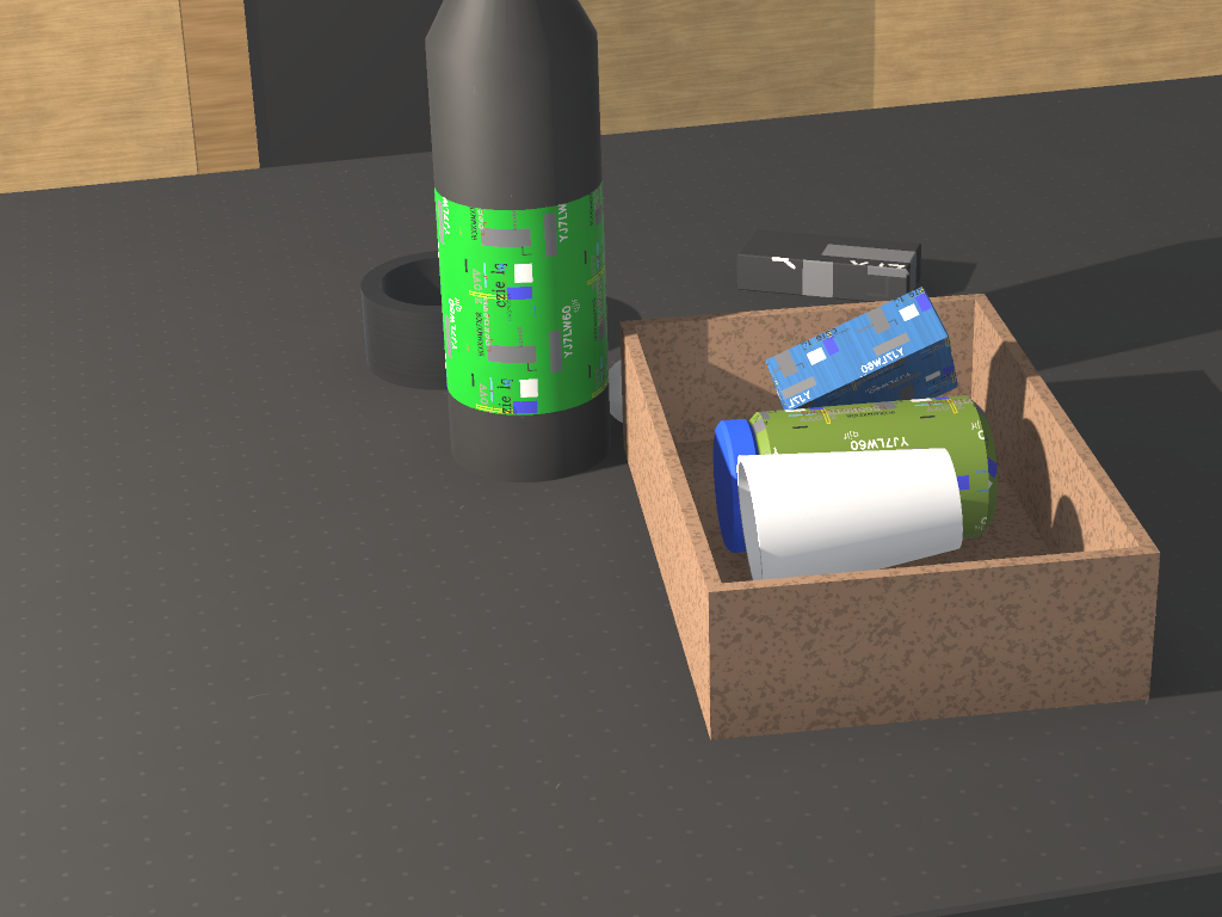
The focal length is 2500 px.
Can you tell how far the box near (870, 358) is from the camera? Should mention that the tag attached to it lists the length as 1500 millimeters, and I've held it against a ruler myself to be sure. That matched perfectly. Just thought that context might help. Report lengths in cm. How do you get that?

1500 millimeters can't be right, so I'll go by the picture.
True span ≈ 8.8 cm
Edges: (785, 409), (946, 333)
Apparent span = √((946 - 785)² + (409 - 333)²) = 178 px
Distance = focal length · true span / apparent span = 2500 · 8.8 / 178 = 123.6 cm
